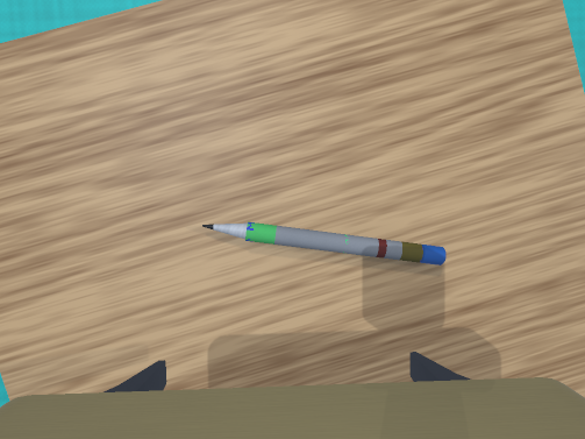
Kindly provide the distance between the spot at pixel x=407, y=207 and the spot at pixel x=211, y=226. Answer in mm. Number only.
109
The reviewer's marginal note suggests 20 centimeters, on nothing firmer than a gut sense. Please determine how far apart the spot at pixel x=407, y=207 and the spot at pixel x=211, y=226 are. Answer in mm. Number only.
109
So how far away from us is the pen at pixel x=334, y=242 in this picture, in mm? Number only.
201
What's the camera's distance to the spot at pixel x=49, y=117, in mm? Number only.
202
